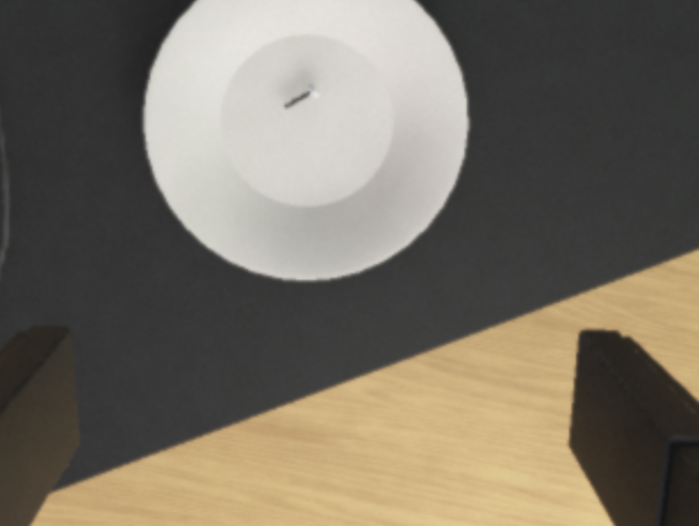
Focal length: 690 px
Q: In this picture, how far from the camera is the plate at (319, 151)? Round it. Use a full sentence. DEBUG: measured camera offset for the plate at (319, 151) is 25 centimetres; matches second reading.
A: The z-distance from the camera to the plate at (319, 151) is 25 centimetres.
